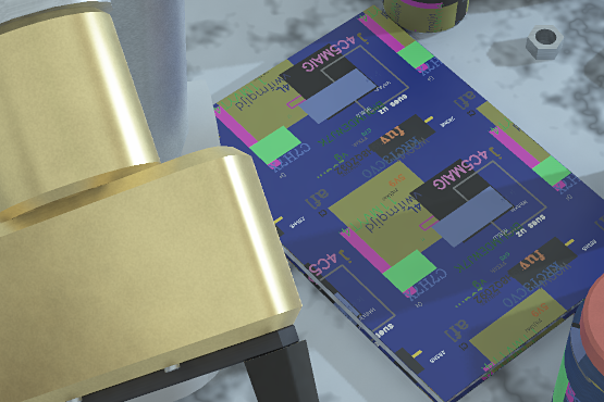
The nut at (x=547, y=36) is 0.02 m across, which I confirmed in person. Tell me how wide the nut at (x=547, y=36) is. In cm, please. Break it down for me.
Real size = 2.0 cm (from the question)
There's nothing to calculate: the width is 2.0 cm.
